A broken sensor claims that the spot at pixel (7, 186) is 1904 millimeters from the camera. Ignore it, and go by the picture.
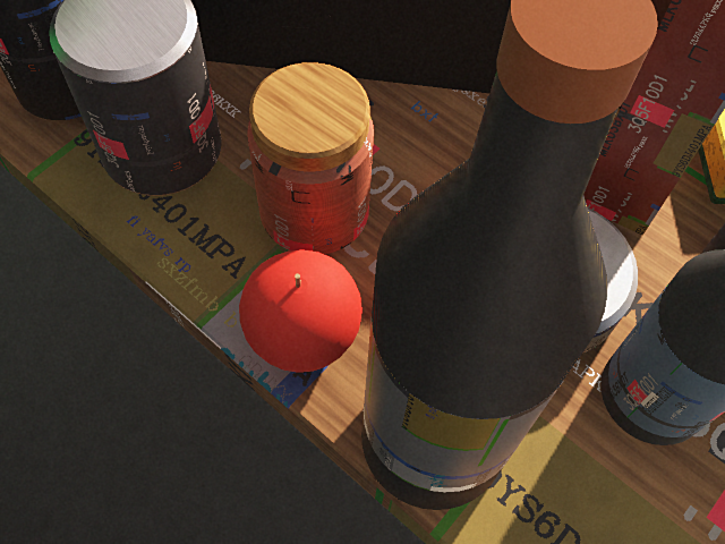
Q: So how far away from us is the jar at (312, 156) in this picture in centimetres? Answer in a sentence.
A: The jar at (312, 156) sits 39.8 centimetres from the camera.
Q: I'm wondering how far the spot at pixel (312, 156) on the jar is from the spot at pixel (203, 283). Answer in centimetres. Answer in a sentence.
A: Measured point to point, the spot at pixel (312, 156) on the jar and the spot at pixel (203, 283) are 11.9 centimetres apart.
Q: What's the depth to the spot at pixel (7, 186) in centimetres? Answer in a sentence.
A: The z-distance from the camera to the spot at pixel (7, 186) is 144.4 centimetres.
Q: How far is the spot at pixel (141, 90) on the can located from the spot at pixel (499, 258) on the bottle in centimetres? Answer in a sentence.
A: Going straight from the spot at pixel (141, 90) on the can to the spot at pixel (499, 258) on the bottle covers 25.5 centimetres.
